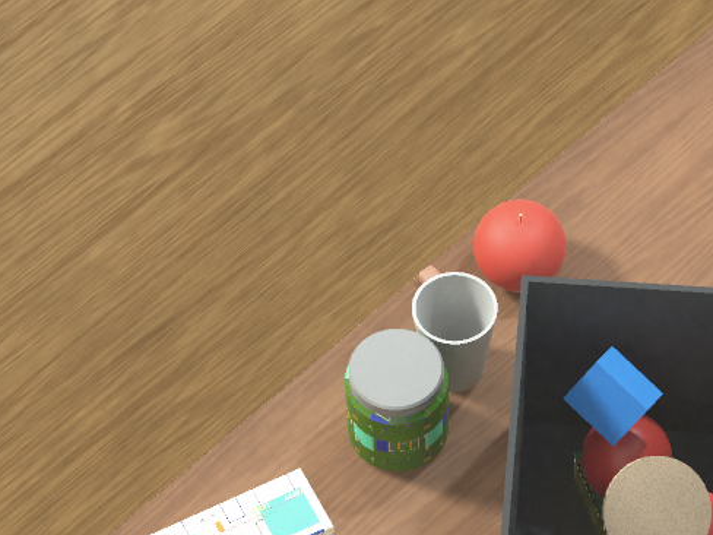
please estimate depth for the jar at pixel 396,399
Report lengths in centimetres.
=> 249 cm.
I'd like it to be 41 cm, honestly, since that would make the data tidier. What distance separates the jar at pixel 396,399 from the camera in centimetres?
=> 249 cm.
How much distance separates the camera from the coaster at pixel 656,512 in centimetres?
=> 238 cm.
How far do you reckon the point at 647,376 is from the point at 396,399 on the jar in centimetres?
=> 21 cm.
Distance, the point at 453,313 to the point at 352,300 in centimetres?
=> 75 cm.
